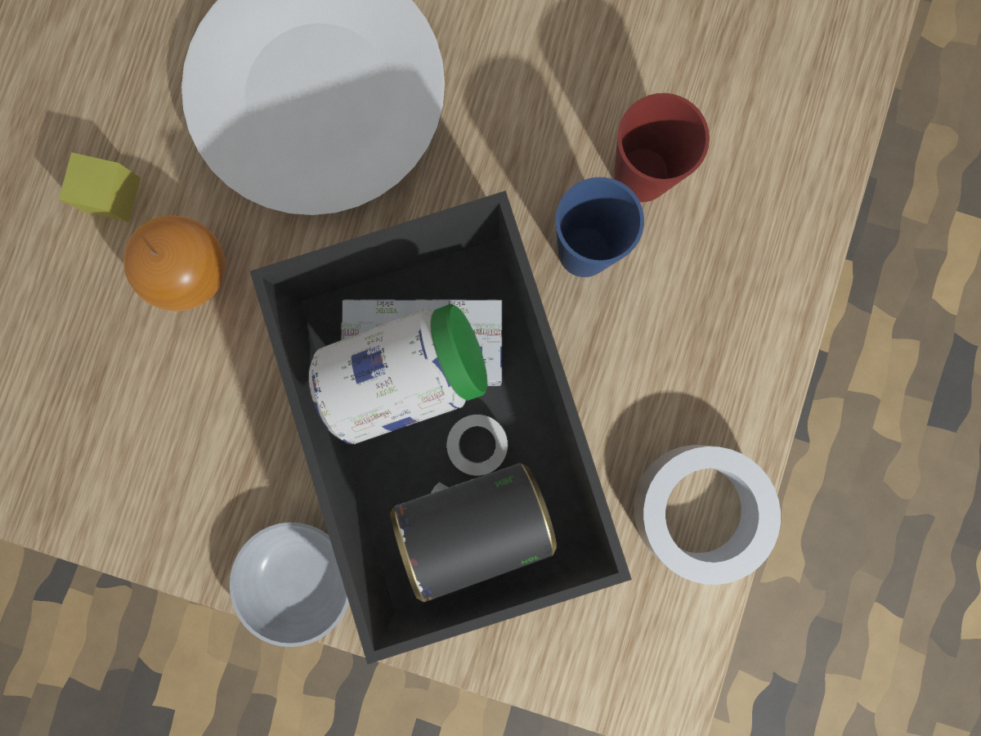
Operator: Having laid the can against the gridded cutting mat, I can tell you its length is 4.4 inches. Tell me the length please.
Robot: 4.4 inches.
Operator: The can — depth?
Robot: About 23.4 inches.
